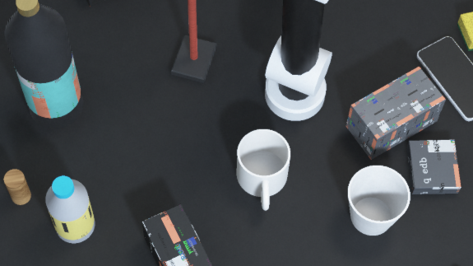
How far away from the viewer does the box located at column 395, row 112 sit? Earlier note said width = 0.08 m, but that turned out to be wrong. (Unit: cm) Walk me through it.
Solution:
True size ~ 9.5 cm
Opposite edges: (380, 87), (410, 137)
Size in pixels = sqrt((410 - 380)**2 + (137 - 87)**2) = 58 px
Focal length ~ 1080 px
Distance from the camera = focal length * true size / size in pixels = 1080 * 9.5 / 58 = 176.9 cm
